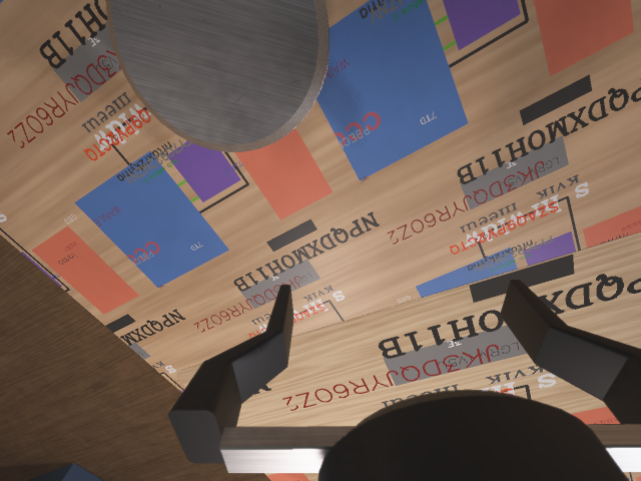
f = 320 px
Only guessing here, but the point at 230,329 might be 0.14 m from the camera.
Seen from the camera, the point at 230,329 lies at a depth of 0.234 m.
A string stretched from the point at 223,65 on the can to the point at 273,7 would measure 0.028 m.
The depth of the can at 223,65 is 0.122 m.
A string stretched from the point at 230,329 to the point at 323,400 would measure 0.104 m.
